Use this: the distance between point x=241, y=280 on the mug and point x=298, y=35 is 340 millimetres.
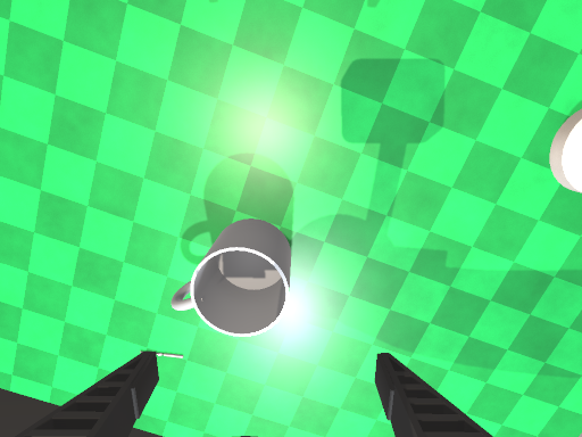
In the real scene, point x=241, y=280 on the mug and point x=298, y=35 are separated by 340 millimetres, point to point.
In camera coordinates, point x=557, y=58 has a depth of 412 millimetres.
